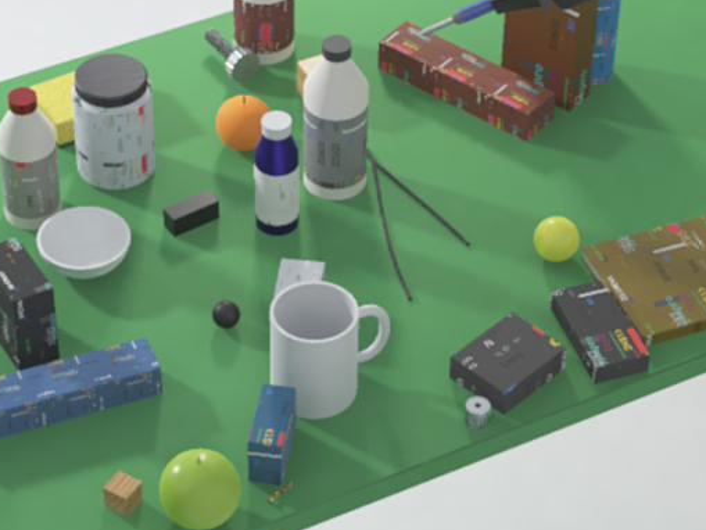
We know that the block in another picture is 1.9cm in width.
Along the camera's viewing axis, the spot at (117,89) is 255cm out.
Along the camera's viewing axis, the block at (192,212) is 257cm out.
